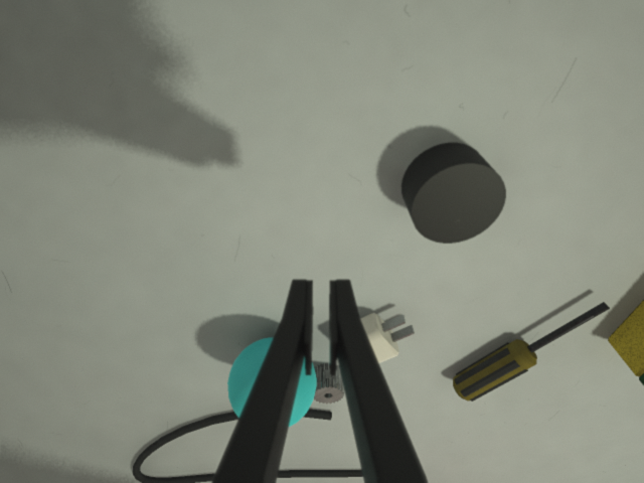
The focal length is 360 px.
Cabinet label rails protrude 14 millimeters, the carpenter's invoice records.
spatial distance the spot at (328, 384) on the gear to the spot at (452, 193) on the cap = 166 millimeters
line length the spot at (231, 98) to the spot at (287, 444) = 323 millimeters
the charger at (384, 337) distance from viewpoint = 229 millimeters
